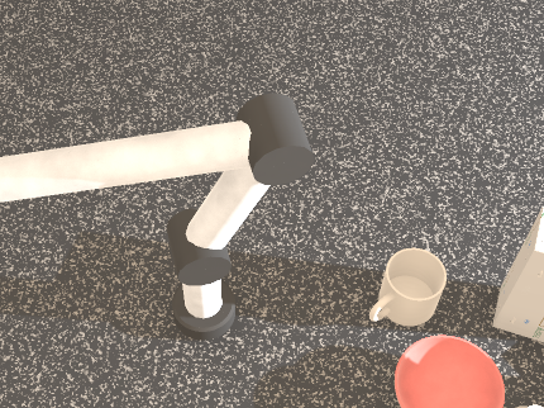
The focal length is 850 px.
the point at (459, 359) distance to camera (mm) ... 1138
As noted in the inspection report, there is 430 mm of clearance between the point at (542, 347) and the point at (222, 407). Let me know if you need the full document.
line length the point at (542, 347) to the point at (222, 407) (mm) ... 430
